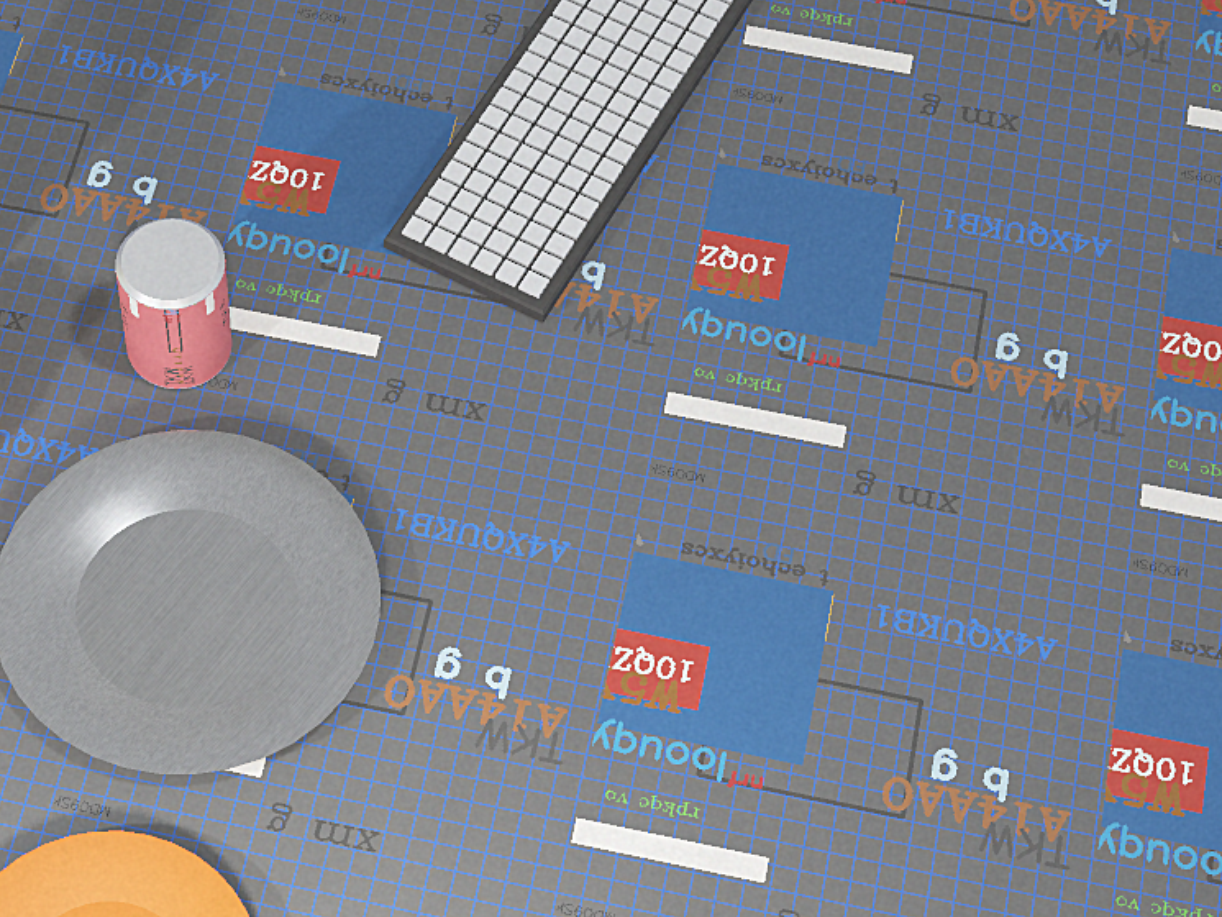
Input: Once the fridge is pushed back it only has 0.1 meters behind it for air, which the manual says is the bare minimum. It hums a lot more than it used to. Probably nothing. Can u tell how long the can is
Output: 0.12 meters
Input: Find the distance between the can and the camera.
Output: 2.01 meters
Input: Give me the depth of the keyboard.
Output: 2.21 meters
